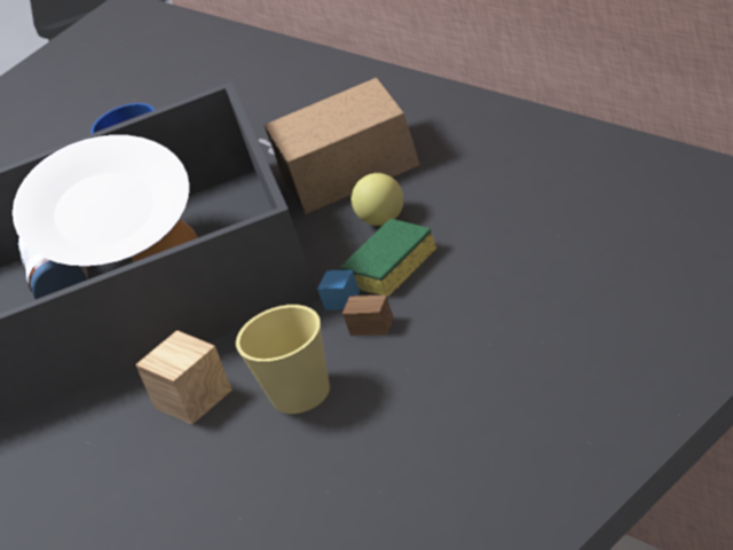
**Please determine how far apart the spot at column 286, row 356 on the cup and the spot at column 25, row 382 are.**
About 1.1 feet

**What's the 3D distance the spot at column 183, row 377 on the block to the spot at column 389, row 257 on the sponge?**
About 0.9 feet

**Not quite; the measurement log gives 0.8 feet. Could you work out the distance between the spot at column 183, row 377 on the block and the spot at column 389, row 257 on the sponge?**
0.8 feet

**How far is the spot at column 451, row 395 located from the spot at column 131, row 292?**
About 1.1 feet

